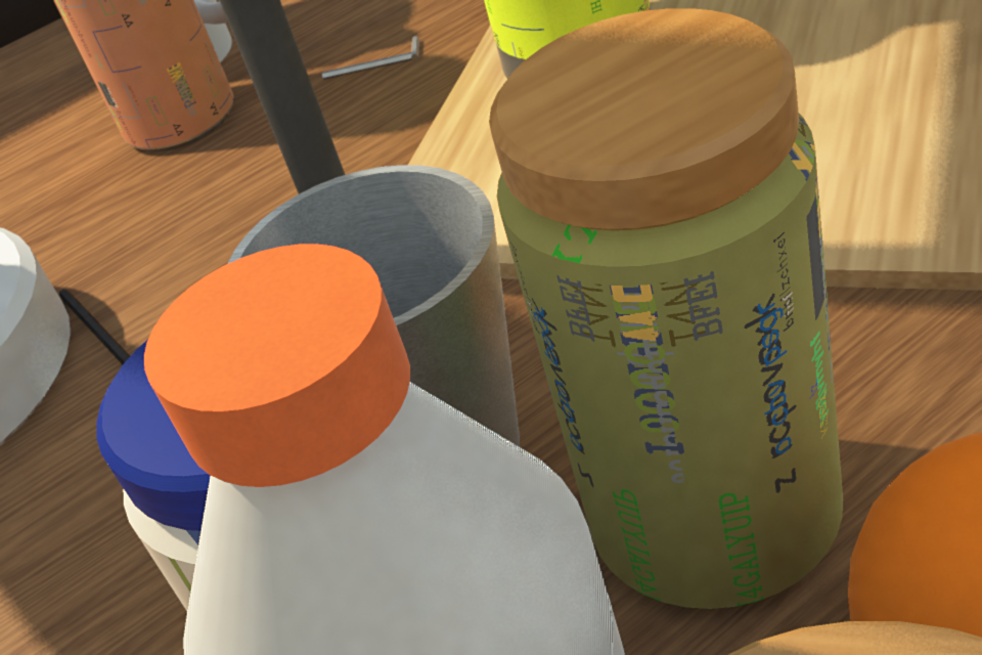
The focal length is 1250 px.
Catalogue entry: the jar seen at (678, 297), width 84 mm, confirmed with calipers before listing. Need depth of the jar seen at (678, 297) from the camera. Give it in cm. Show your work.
Actual span: about 8.4 cm (as stated)
Endpoints: (532, 325), (826, 294)
Span in pixels = sqrt((826 - 532)^2 + (325 - 294)^2) = 296 px
Depth = focal length * actual span / span in pixels = 1250 * 8.4 / 296 = 35.5 cm
